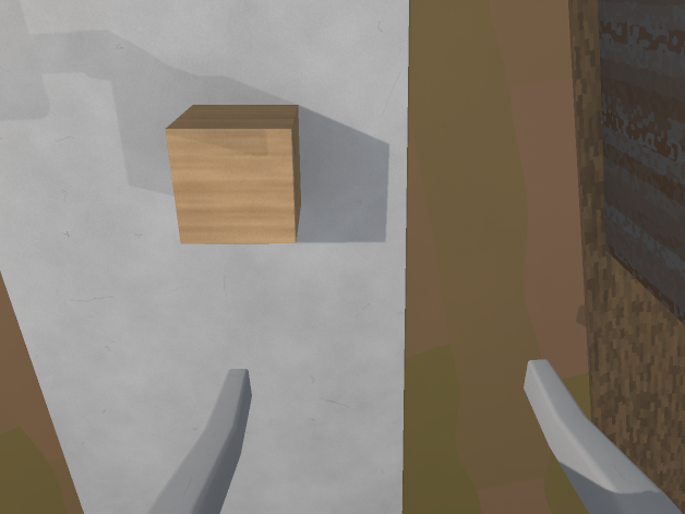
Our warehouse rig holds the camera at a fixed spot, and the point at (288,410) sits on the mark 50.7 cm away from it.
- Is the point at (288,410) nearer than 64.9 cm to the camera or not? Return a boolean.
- True
